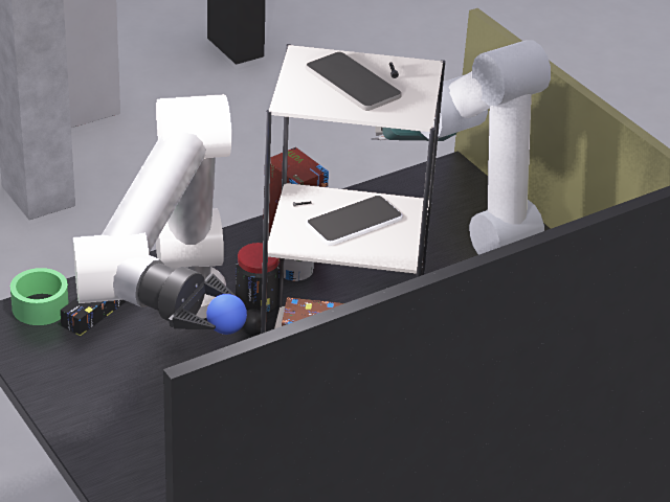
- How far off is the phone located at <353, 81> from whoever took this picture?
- 2.46 meters.
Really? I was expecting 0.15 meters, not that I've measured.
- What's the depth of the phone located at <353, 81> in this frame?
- 2.46 meters.
